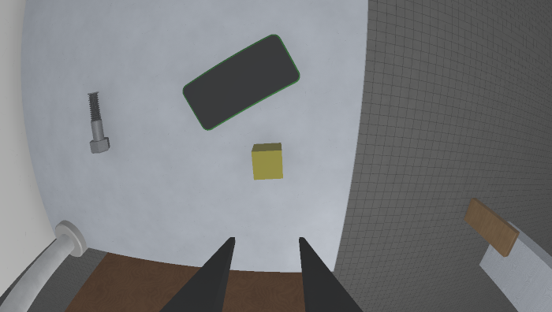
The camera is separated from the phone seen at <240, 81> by 30.9 cm.
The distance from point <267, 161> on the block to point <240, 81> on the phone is 11 cm.
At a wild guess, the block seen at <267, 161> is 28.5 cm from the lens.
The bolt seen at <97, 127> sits 30.9 cm from the camera.
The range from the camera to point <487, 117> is 116.6 cm.
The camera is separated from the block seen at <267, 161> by 31 cm.
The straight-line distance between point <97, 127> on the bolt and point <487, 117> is 187.9 cm.
